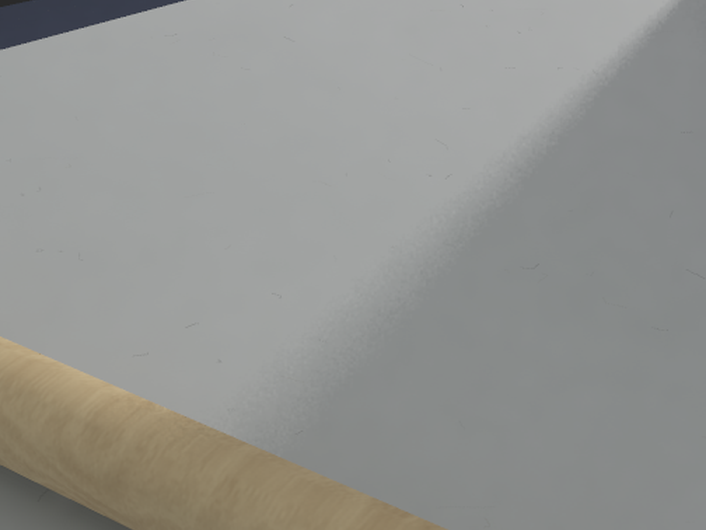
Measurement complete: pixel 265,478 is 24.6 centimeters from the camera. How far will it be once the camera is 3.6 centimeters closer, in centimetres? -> 21 centimeters
